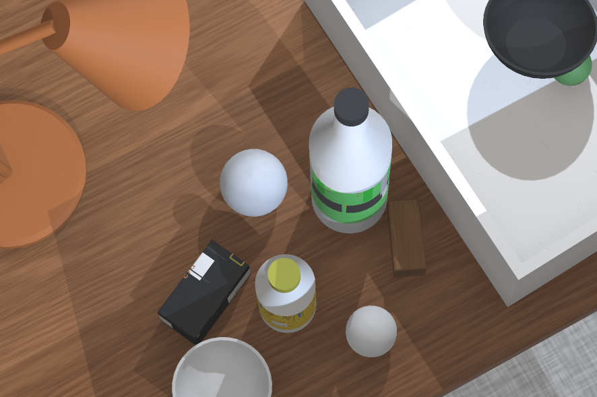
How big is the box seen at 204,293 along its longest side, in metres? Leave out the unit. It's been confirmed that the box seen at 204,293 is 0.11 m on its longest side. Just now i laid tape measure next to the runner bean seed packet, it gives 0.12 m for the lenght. 0.11
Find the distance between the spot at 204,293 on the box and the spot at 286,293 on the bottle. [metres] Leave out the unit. 0.13
